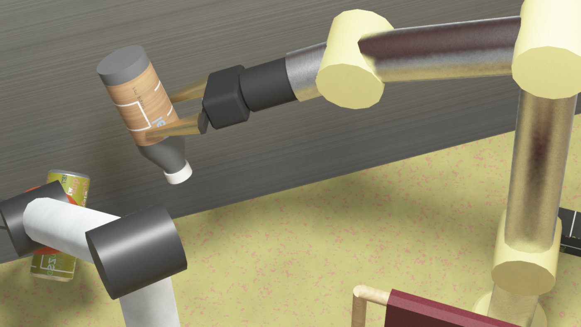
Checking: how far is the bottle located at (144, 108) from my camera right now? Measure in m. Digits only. 1.39
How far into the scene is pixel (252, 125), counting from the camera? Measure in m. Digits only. 1.71
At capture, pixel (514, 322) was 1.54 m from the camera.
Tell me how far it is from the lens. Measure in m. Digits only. 1.54
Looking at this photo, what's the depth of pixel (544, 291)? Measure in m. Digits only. 1.45
